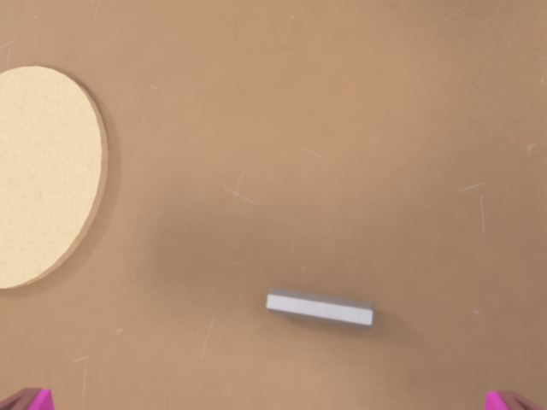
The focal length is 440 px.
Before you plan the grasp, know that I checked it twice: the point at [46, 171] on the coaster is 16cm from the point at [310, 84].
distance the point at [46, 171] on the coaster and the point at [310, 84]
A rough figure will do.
16cm

